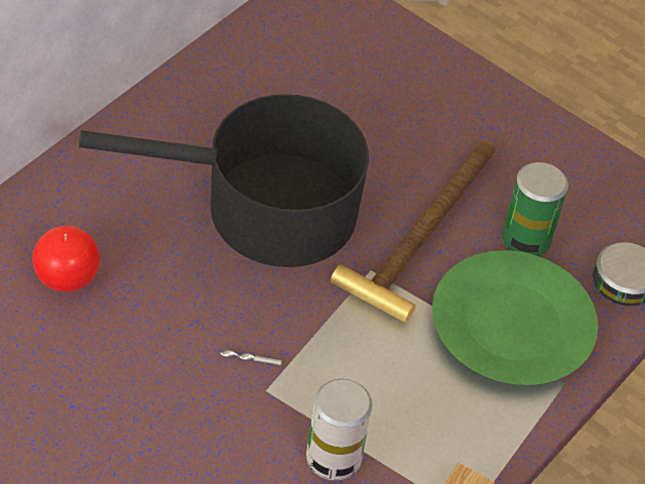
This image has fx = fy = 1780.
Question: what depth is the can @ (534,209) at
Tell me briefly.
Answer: Its depth is about 7.4 feet.

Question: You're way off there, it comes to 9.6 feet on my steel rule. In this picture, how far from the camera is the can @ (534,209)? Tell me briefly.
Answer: 9.6 feet, going by the figure you gave.

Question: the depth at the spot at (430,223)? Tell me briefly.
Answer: Depth: 9.9 feet.

